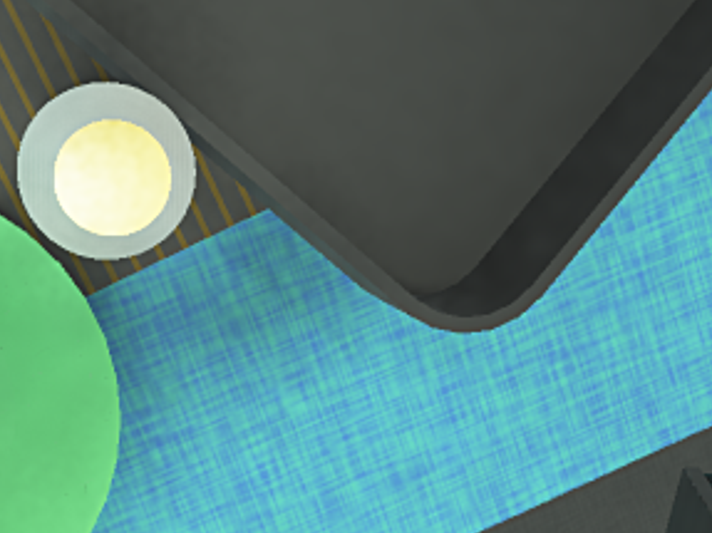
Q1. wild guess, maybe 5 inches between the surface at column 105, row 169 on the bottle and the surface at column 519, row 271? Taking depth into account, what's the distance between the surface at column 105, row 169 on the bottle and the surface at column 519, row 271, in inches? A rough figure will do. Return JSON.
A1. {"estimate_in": 9}

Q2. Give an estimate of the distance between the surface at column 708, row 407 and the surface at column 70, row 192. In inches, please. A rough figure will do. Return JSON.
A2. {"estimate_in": 15}

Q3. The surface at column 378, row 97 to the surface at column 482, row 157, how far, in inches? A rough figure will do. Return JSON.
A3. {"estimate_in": 2}

